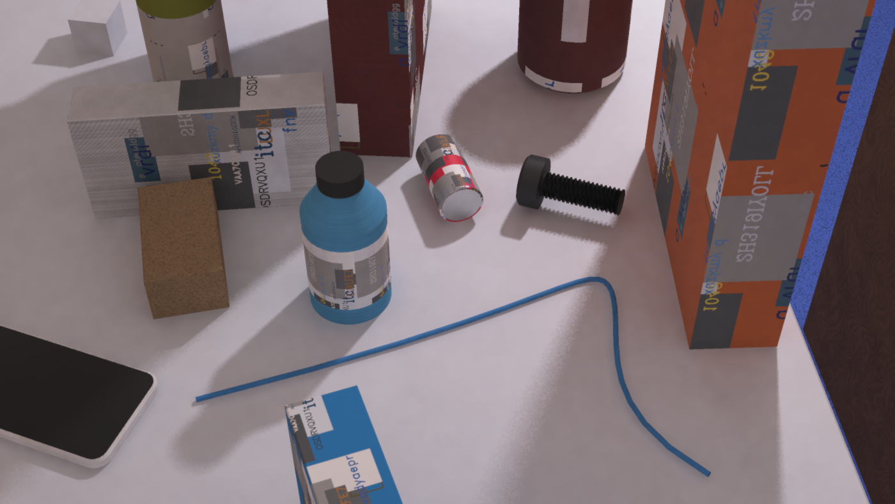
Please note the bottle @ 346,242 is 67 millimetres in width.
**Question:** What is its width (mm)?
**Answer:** 67

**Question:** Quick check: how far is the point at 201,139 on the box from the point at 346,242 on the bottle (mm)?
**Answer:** 188

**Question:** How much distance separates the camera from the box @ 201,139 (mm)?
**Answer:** 1068

